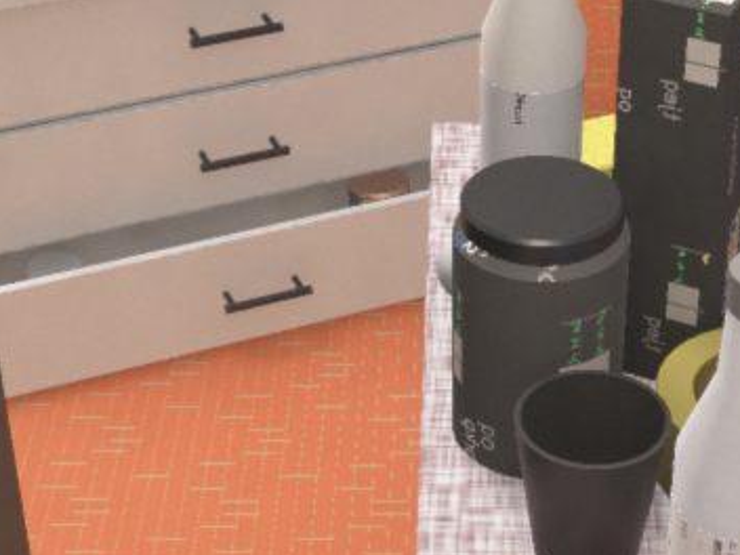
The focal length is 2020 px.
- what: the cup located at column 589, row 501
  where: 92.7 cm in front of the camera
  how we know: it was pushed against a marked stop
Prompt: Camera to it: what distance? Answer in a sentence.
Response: I'll go with the given 92.7 cm.

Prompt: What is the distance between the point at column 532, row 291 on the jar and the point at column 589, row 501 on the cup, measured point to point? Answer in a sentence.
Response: I get 10.4 cm.

